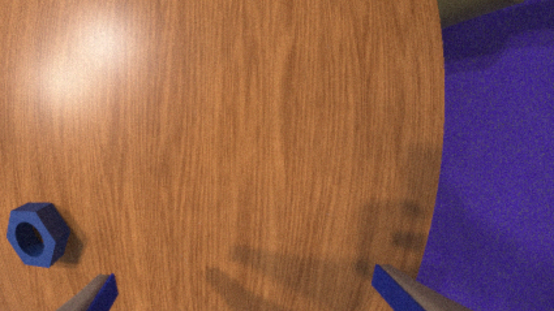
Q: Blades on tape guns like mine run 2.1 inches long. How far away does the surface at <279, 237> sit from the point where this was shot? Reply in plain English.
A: Somewhere near 7 inches.
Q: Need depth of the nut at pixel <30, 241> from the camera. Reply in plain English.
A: 5 inches, roughly.
